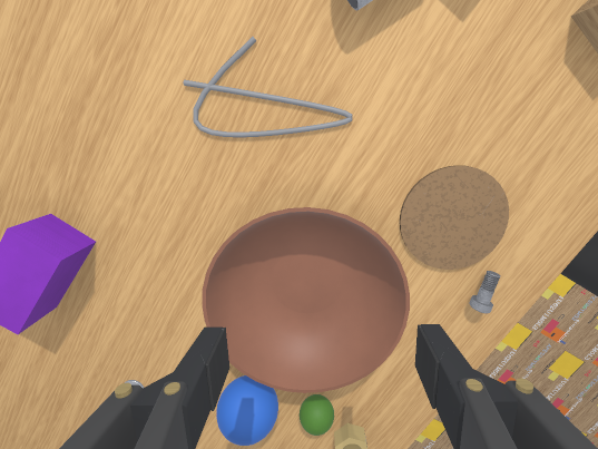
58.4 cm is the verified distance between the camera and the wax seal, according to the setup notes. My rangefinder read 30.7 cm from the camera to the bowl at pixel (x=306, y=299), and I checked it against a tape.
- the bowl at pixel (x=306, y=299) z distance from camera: 30.7 cm
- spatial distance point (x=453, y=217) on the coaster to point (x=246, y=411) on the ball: 24.4 cm
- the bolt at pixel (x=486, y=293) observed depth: 28.5 cm
